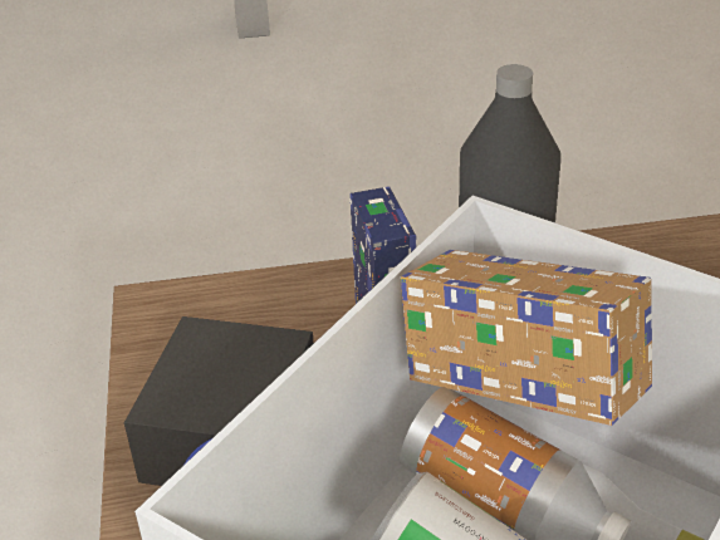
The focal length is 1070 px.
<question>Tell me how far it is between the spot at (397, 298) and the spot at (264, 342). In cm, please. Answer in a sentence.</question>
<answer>It comes to 19.3 centimetres.</answer>
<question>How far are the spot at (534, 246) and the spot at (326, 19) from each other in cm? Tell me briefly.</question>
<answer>Roughly 242.3 centimetres in a straight line.</answer>
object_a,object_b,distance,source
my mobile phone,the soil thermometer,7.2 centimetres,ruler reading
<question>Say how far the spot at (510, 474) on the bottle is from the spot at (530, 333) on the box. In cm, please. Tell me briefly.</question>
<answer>About 9.9 centimetres apart.</answer>
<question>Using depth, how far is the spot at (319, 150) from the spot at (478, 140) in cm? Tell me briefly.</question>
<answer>roughly 170.3 centimetres</answer>
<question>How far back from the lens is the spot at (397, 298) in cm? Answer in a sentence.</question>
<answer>That's 82.9 centimetres.</answer>
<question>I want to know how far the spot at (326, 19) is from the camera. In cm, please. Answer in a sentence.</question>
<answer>I'd say 317.7 centimetres.</answer>
